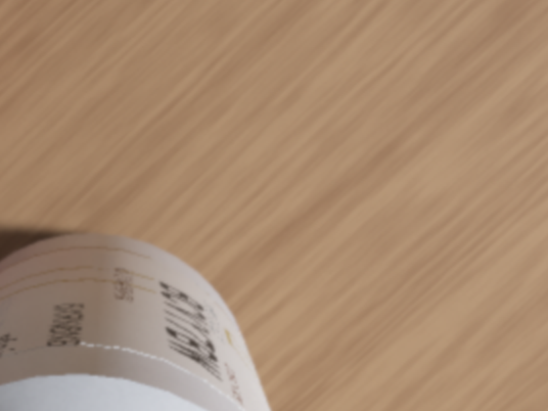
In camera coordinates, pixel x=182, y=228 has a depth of 26.3 centimetres.
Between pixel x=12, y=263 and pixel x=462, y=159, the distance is 9 centimetres.
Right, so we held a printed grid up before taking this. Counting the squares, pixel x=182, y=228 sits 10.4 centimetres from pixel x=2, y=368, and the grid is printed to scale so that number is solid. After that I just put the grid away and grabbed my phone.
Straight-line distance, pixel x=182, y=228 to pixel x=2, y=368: 10.4 centimetres.
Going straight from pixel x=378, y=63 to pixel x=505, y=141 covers 3.2 centimetres.
